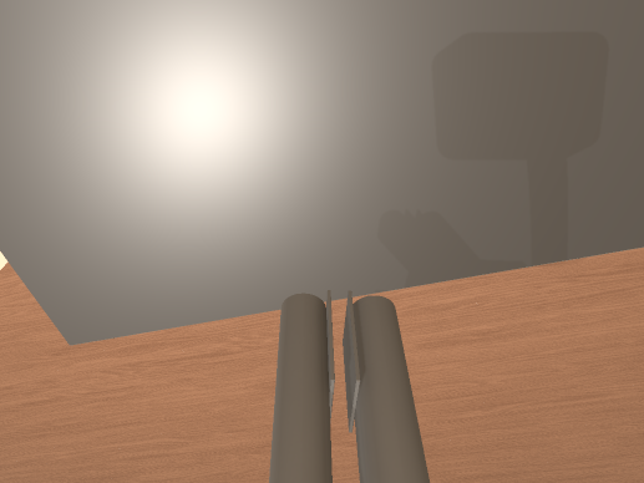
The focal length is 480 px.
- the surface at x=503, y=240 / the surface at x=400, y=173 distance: 6.6 centimeters
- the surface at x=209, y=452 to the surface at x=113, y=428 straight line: 29.2 centimeters
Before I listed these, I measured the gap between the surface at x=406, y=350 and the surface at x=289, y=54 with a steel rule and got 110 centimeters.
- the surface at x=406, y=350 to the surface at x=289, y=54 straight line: 110 centimeters
